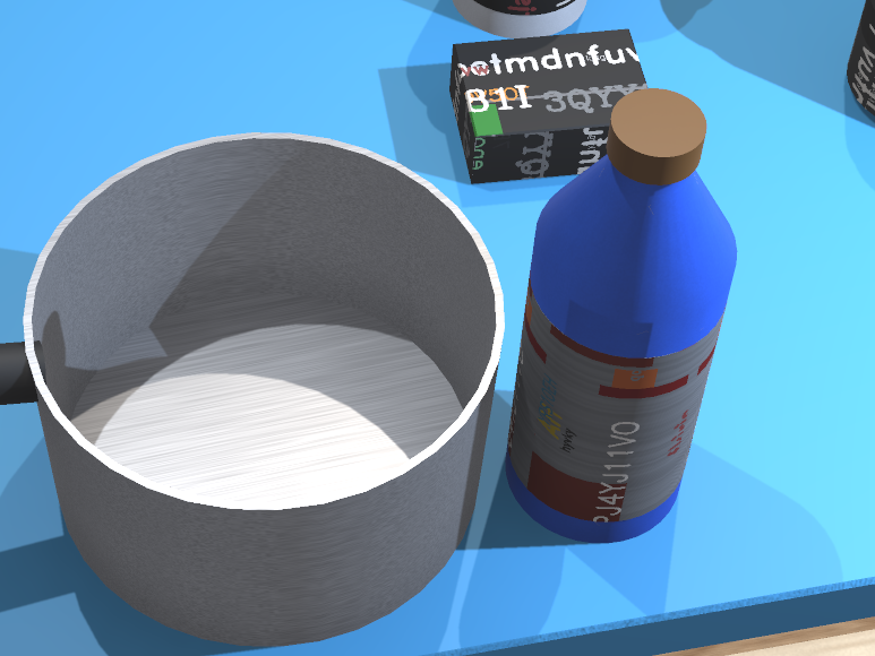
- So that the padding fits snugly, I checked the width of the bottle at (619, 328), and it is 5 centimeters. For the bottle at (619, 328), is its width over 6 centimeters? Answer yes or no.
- no
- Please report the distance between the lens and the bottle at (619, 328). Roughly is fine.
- Depth: 51 centimeters.
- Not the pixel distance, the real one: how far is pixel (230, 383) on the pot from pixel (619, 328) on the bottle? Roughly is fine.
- Straight line: 15 centimeters.
